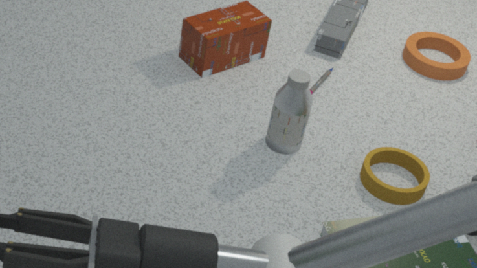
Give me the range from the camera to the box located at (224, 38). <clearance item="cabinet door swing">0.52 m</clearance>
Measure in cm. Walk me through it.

Physical size ≈ 9.4 cm
Endpoints: (216, 9), (233, 67)
Size in pixels = √((233 − 216)² + (67 − 9)²) = 60 px
Focal length ≈ 800 px
Distance = focal length × physical size / size in pixels = 800 × 9.4 / 60 = 125.3 cm
